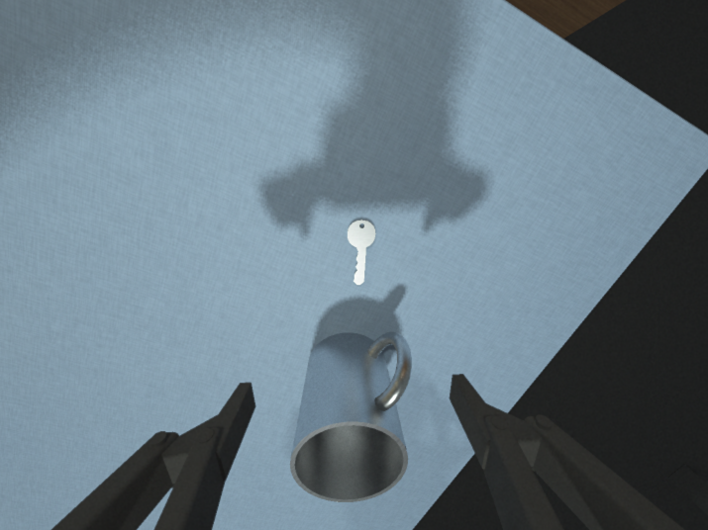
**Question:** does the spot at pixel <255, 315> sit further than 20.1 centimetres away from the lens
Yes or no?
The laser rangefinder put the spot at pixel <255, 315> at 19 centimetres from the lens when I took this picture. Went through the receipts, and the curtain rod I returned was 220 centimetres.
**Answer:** no

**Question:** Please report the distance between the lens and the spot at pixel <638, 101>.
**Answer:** 15.3 centimetres

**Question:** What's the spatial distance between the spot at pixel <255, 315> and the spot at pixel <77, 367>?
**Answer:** 14.8 centimetres

